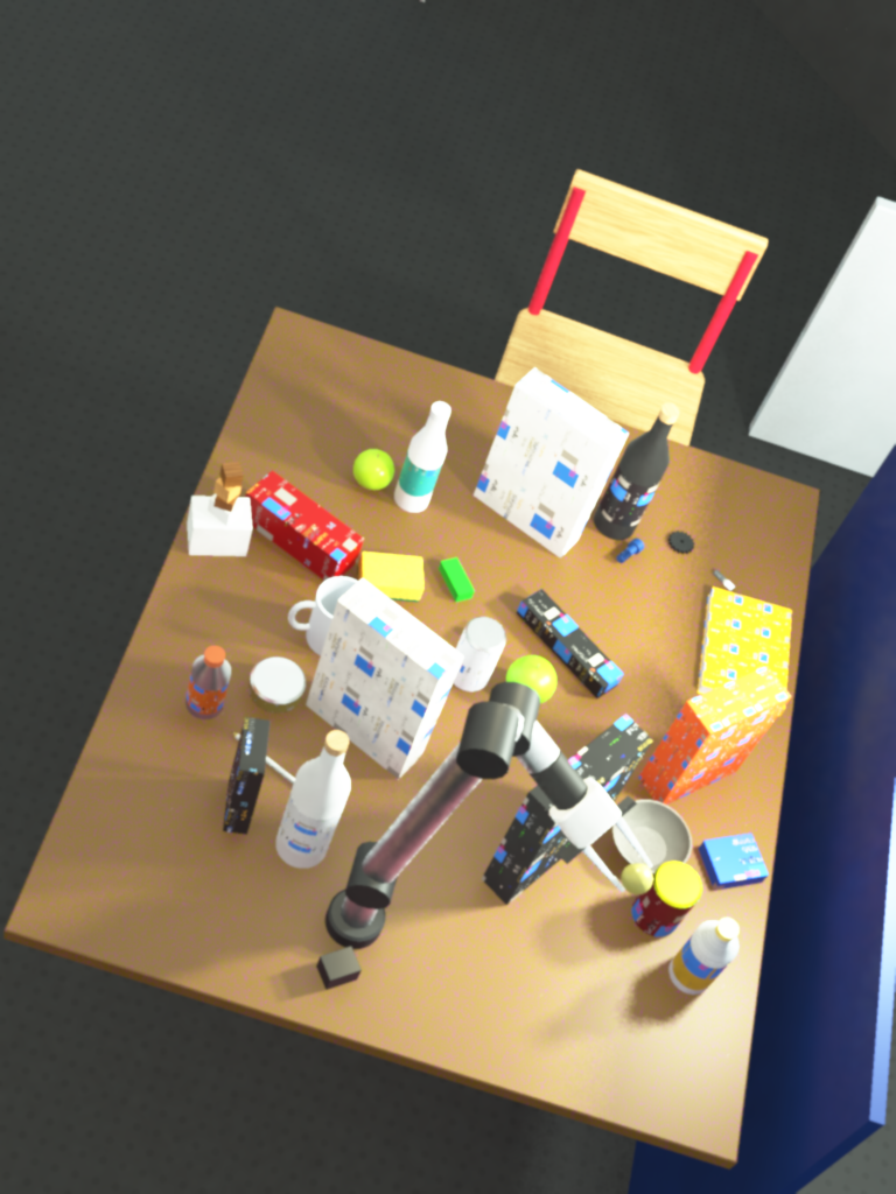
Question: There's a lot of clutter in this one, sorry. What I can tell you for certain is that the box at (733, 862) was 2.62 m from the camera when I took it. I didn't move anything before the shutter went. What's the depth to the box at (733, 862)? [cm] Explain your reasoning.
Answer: Depth = 262.0 cm, as given
Answer: 262.0 cm
